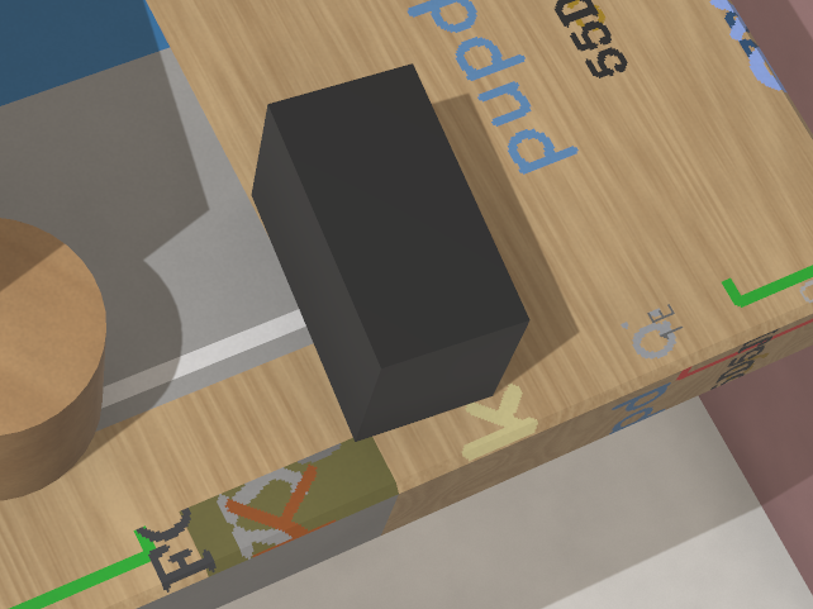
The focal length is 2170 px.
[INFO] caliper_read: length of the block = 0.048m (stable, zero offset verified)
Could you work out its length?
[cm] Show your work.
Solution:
Real size ~ 4.8 cm (as stated)
There's nothing to calculate: the length is 4.8 cm.
